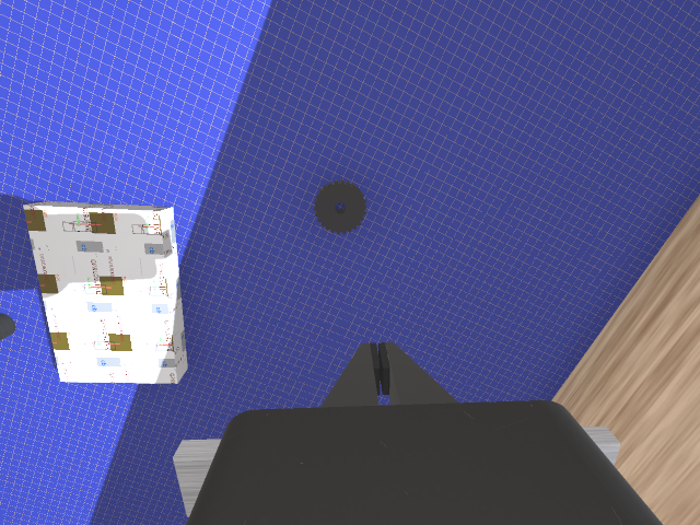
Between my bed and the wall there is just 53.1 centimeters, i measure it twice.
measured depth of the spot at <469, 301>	33.6 centimeters
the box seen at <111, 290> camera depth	29 centimeters
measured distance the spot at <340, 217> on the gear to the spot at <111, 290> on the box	19.8 centimeters
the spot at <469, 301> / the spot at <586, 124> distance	17.9 centimeters
